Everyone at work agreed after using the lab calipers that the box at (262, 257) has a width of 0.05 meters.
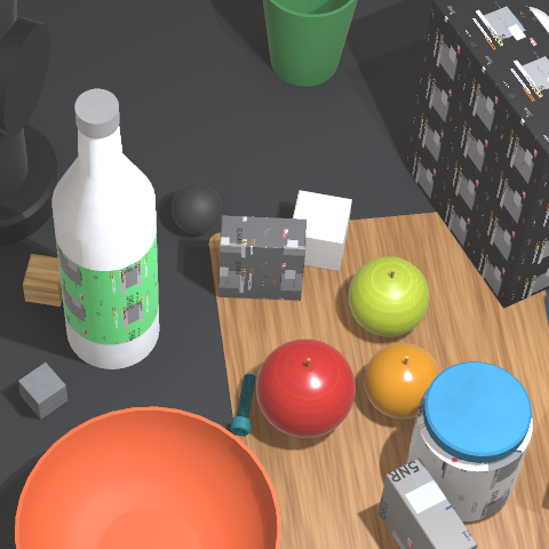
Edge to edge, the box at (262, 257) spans 0.05 meters.
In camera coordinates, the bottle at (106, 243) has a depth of 1 meter.
